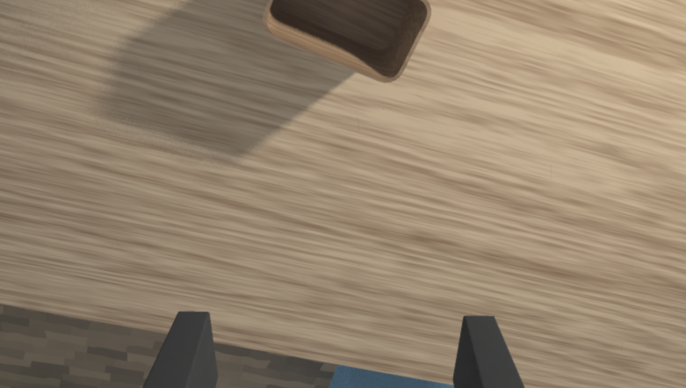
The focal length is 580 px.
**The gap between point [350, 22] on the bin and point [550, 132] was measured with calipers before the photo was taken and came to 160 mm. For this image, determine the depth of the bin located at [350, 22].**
357 mm

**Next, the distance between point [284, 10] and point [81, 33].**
126 mm

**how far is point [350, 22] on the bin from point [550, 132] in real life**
160 mm

